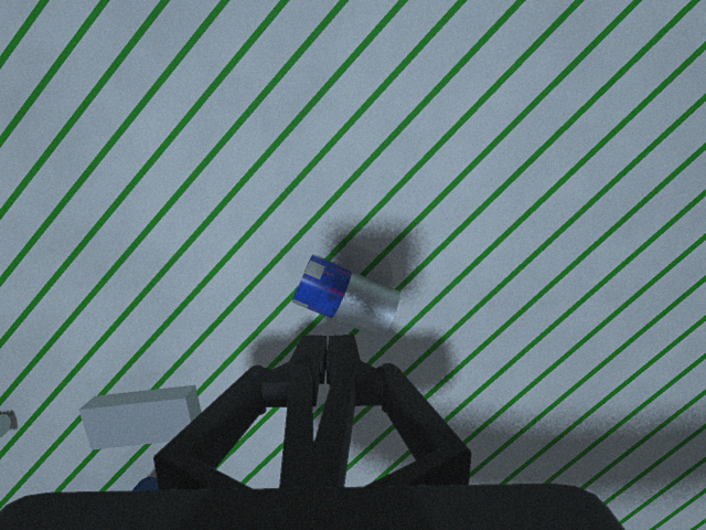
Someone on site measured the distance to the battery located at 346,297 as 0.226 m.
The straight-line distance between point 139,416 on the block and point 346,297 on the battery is 0.168 m.
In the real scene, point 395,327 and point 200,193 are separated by 0.158 m, point to point.
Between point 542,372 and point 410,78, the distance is 0.221 m.
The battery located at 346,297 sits 0.226 m from the camera.
